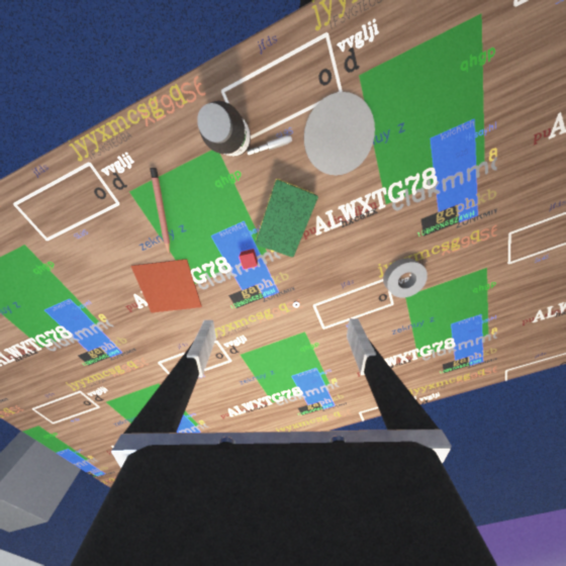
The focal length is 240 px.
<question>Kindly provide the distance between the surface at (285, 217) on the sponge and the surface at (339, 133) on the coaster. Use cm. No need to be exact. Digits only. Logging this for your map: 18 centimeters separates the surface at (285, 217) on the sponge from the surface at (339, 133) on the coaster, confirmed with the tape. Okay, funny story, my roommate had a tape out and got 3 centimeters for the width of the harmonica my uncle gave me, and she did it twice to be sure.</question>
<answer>18</answer>
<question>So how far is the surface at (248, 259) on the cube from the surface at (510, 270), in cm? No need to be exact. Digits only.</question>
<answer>64</answer>
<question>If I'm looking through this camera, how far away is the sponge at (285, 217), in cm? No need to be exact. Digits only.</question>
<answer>47</answer>
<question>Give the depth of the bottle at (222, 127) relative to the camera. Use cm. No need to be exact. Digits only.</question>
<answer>30</answer>
